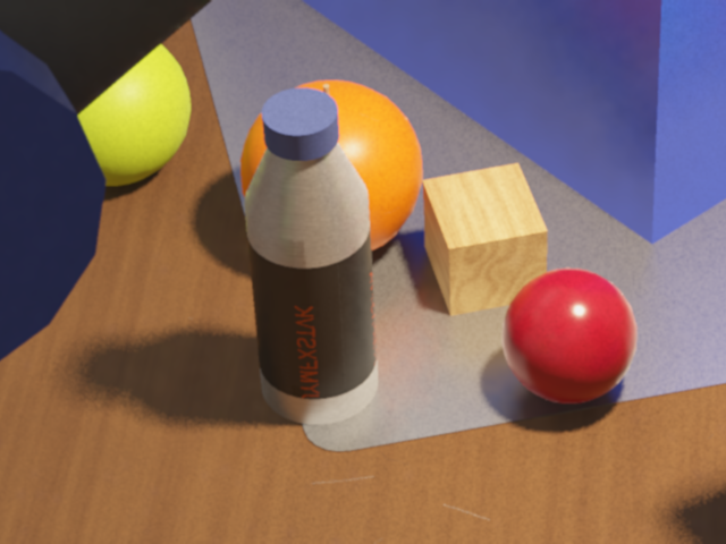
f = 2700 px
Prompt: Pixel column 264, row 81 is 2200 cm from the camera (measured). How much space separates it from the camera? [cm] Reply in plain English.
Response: That 2200 cm doesn't fit this picture. I'd estimate 131.7 cm.

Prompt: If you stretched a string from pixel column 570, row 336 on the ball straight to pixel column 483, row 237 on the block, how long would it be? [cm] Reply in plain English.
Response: 8 cm or so.

